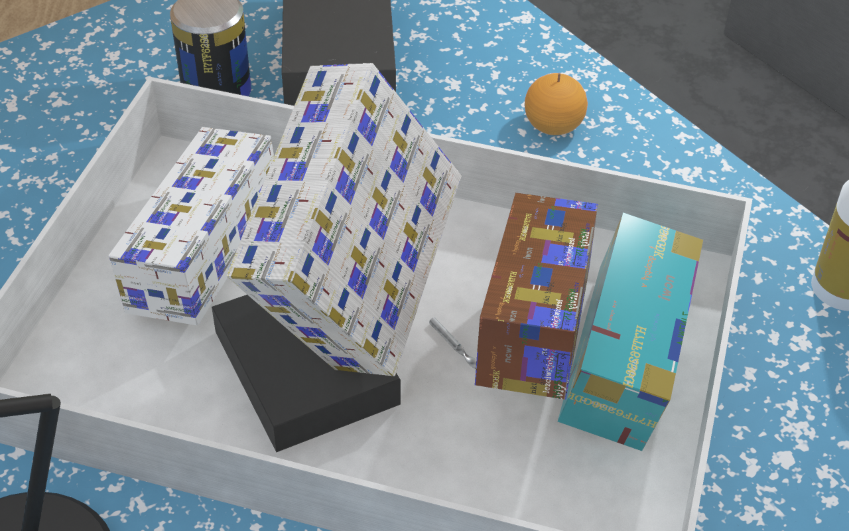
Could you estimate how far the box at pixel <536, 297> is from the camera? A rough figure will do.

1.04 metres

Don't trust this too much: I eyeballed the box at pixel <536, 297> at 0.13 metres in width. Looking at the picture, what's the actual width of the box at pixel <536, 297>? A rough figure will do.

0.07 metres

